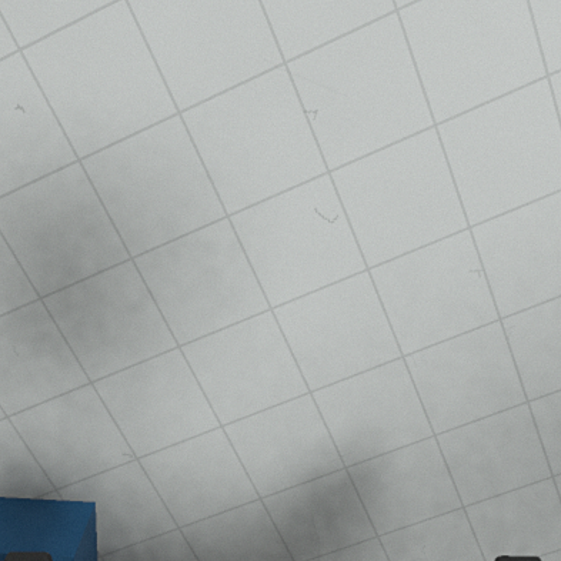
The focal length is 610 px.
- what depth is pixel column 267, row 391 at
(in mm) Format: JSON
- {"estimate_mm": 169}
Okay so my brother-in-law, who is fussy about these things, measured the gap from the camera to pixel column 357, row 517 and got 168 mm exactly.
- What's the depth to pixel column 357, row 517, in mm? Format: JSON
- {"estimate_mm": 168}
